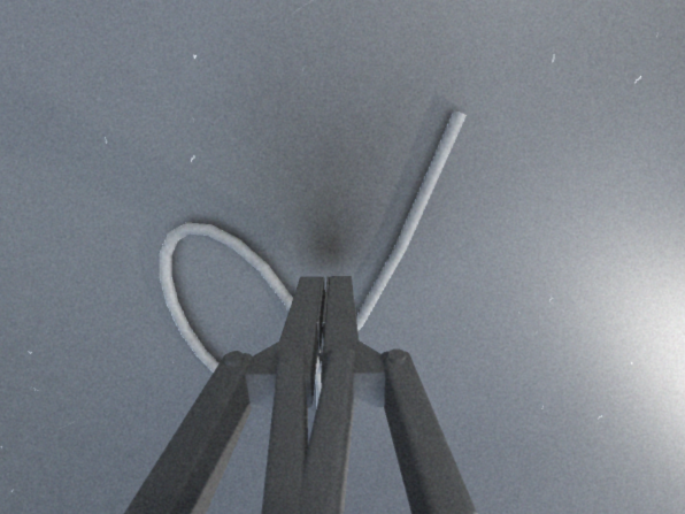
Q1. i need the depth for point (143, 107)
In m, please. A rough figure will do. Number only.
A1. 0.14

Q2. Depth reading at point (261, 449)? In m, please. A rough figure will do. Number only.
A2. 0.21

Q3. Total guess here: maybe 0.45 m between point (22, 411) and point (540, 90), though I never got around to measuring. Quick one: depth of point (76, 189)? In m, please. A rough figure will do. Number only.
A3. 0.16

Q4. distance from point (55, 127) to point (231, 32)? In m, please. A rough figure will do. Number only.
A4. 0.07

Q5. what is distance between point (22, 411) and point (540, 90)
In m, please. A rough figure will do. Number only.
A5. 0.27

